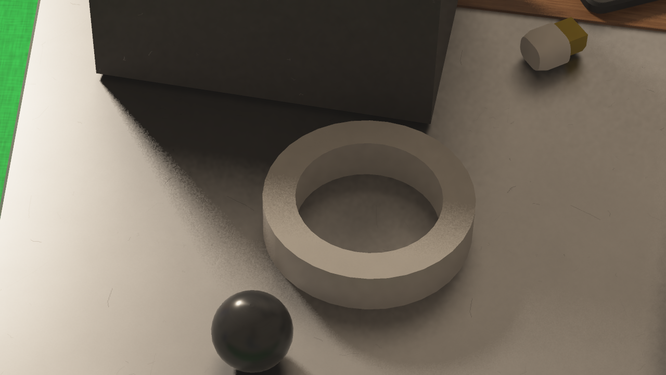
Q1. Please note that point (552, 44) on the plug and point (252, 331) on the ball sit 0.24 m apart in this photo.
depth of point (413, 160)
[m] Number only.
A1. 0.871

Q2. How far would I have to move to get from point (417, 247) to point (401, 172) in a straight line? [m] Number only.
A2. 0.061

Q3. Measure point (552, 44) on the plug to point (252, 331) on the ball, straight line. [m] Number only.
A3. 0.24

